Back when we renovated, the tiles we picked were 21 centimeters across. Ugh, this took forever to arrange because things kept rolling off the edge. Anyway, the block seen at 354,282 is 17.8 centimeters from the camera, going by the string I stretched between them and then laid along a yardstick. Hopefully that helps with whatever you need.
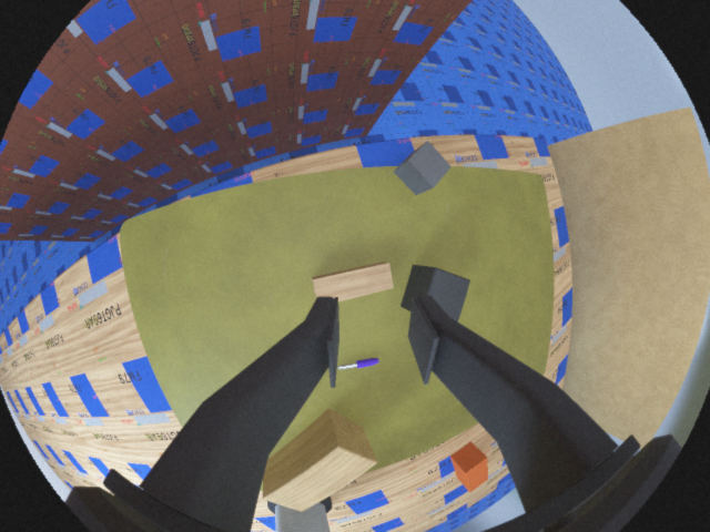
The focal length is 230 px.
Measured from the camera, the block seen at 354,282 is 17.8 centimeters away.
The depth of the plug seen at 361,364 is 19.4 centimeters.
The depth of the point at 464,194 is 21.8 centimeters.
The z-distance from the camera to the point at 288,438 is 18.8 centimeters.
